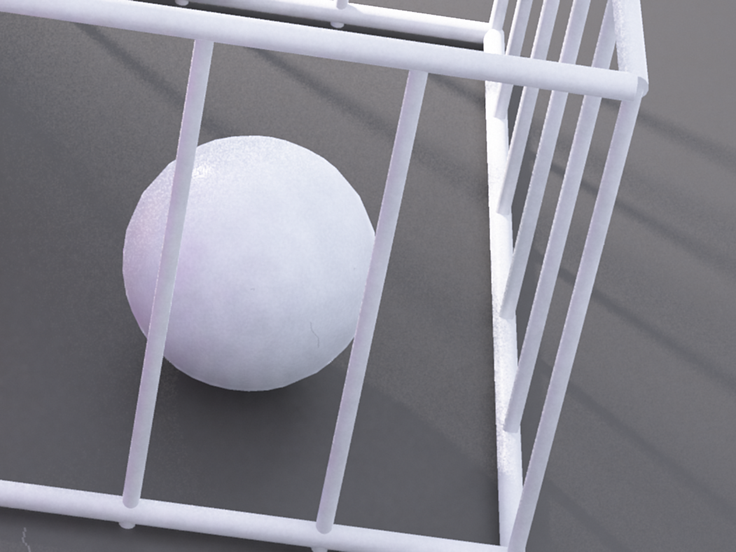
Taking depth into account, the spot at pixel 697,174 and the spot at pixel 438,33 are 0.09 m apart.
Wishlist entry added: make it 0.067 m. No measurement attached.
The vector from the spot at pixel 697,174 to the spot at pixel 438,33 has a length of 0.09 m.
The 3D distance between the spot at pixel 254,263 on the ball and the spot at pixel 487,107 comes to 0.173 m.
